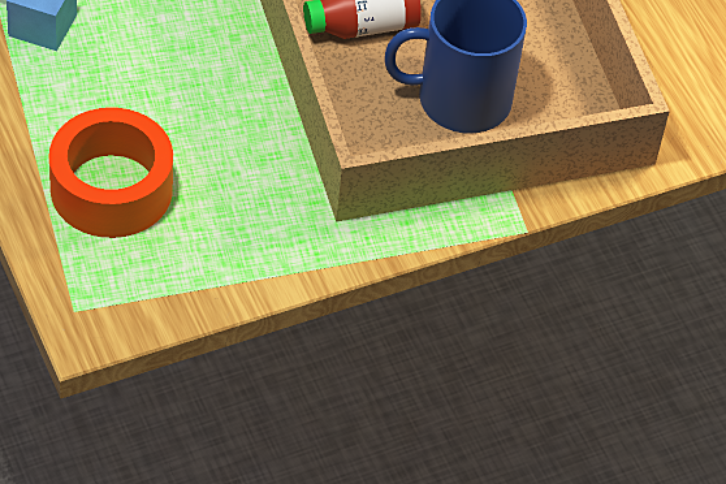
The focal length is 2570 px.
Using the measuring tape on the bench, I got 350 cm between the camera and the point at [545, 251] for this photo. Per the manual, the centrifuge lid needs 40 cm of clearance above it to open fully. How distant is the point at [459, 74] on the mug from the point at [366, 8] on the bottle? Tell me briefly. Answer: It comes to 15 cm.
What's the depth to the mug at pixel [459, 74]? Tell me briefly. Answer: 258 cm.
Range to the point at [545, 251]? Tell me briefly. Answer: The depth is 350 cm.
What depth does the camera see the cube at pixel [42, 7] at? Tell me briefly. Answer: That's 264 cm.
